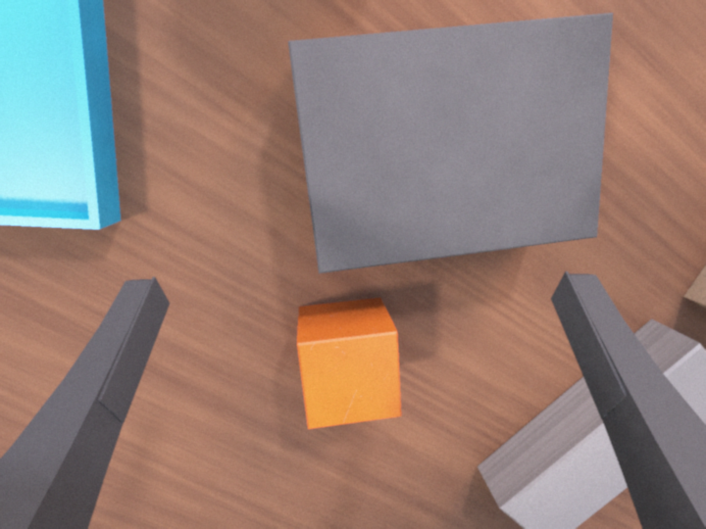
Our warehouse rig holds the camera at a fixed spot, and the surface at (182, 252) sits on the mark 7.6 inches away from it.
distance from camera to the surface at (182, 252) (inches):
7.6
